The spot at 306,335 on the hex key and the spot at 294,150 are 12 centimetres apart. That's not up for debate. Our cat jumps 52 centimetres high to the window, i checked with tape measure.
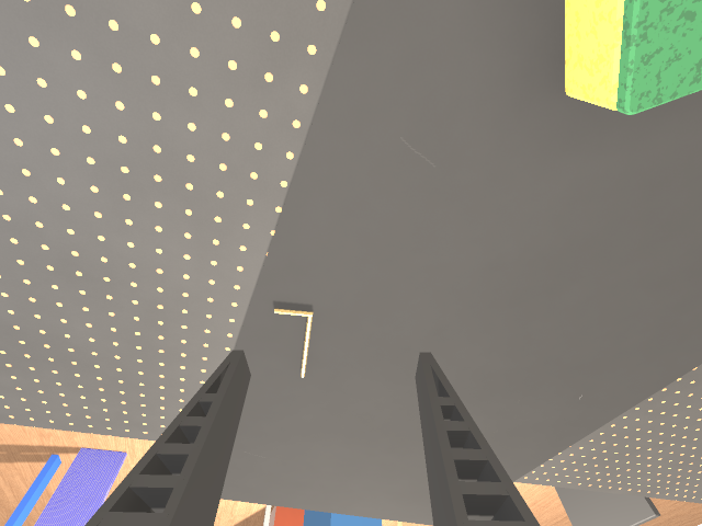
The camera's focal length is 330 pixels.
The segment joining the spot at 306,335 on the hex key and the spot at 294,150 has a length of 12 centimetres.
